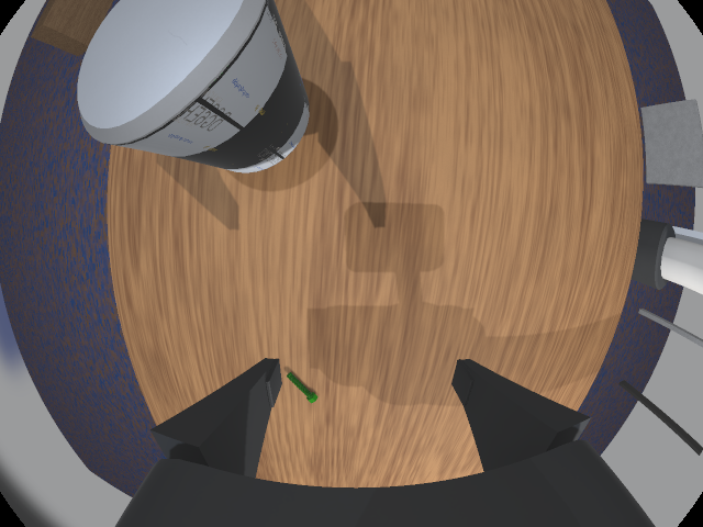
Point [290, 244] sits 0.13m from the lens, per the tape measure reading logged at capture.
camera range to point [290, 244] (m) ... 0.13
